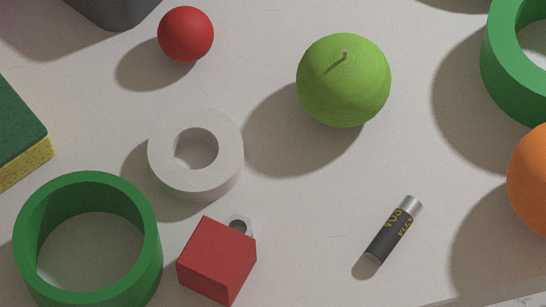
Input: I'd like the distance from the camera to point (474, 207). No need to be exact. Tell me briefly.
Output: The camera is separated from point (474, 207) by 96 cm.
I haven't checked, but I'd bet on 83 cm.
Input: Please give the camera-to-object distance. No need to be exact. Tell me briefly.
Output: The depth of point (474, 207) is 96 cm.
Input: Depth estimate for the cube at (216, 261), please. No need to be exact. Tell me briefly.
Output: Relative to the camera, the cube at (216, 261) sits at a depth of 90 cm.
